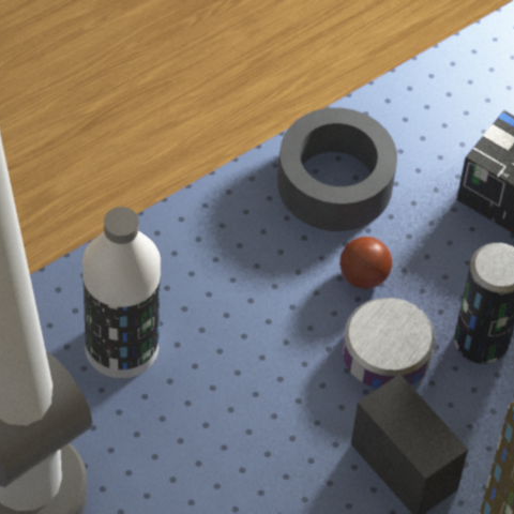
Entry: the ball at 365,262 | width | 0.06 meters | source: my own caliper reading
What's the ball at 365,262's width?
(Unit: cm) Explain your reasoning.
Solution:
True size ≈ 6.0 cm, as given
No estimate is needed, so the answer is 6.0 cm.
